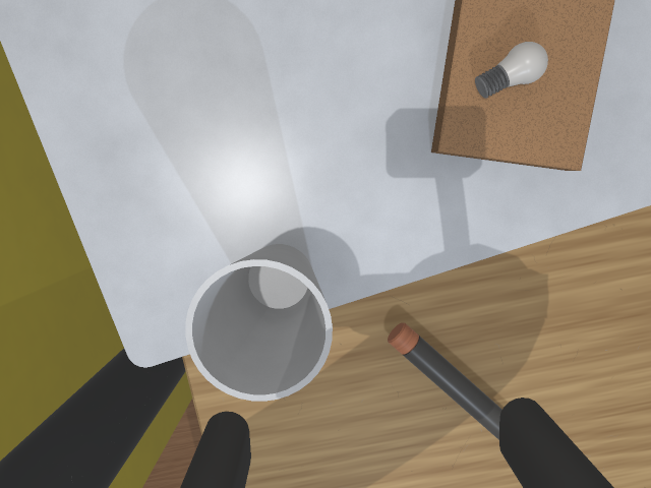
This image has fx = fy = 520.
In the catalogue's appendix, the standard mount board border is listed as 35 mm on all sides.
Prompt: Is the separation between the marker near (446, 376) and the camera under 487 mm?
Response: yes

